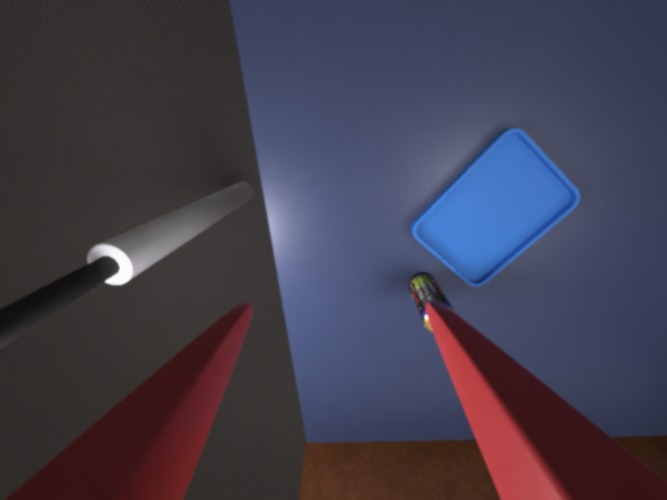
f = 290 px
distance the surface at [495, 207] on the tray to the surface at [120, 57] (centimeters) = 150
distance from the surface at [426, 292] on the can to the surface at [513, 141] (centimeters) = 29
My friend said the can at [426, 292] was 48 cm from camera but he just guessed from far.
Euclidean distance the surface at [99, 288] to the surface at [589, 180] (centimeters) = 206
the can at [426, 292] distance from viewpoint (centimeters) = 50
